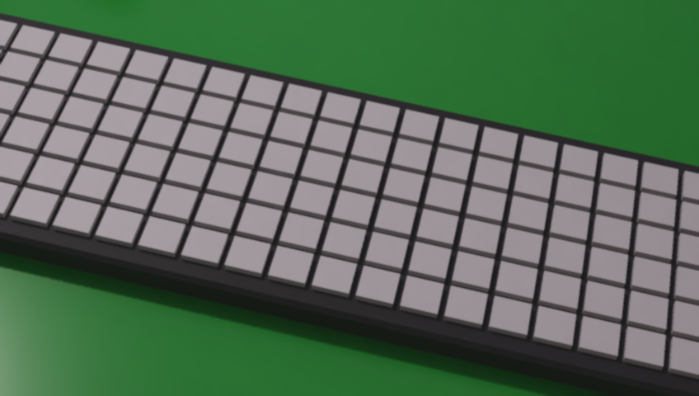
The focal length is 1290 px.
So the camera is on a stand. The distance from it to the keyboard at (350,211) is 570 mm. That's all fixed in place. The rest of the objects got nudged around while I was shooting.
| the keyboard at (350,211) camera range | 570 mm. |
